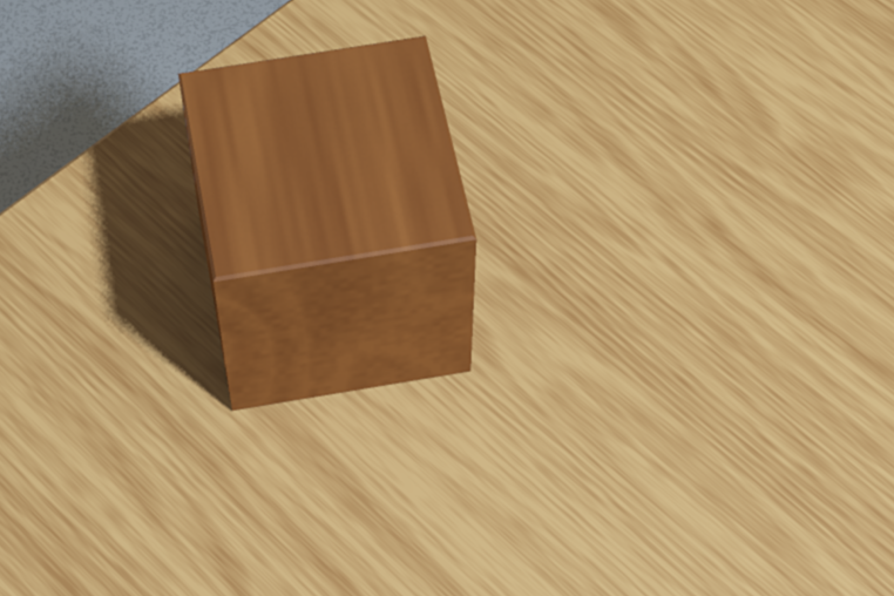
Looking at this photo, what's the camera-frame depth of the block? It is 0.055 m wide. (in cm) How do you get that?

True size ≈ 5.5 cm, as given
Edge pixels: (204, 242), (466, 199)
Size in the image = √((466 - 204)² + (242 - 199)²) = 266 px
Focal length ≈ 2160 px
Distance = focal length · true size / size in the image = 2160 · 5.5 / 266 = 44.7 cm
